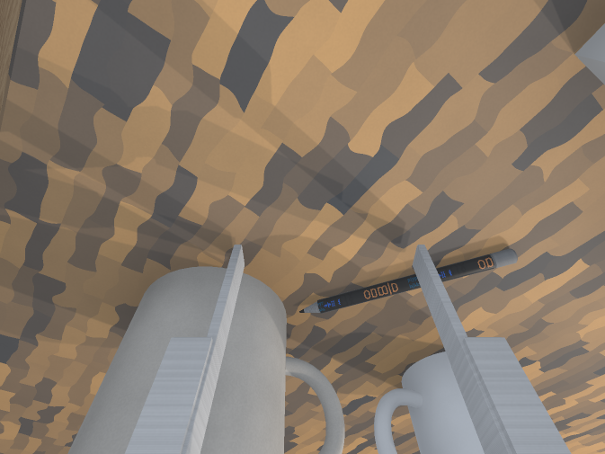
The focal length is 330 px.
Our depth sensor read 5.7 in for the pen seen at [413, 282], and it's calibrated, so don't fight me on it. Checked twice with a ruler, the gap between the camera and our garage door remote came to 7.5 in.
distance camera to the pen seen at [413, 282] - 5.7 in
